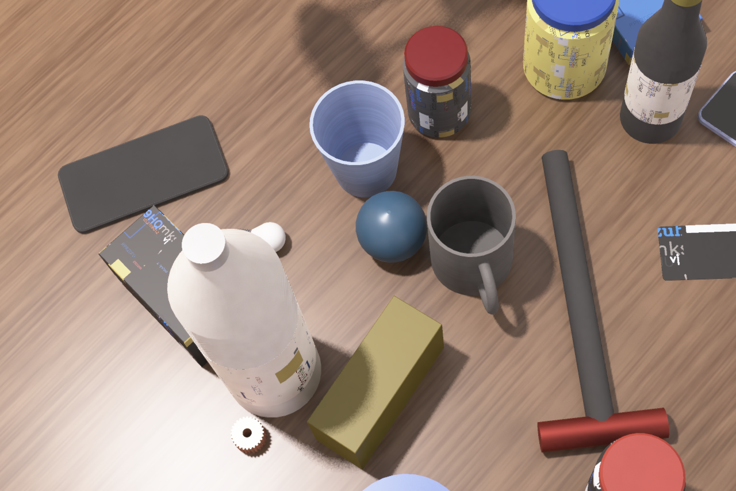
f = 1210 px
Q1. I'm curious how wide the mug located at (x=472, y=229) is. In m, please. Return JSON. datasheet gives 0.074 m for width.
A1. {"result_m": 0.074}

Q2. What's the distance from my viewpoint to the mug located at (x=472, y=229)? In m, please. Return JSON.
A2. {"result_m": 1.14}

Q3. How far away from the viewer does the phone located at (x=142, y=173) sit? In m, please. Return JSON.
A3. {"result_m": 1.187}

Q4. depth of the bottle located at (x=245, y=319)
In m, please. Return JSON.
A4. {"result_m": 0.869}

